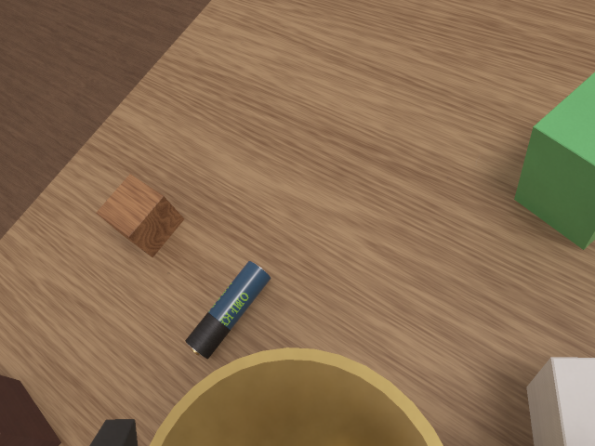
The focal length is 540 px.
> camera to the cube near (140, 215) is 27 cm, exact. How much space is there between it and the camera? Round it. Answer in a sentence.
No need to estimate: it's 27 cm.
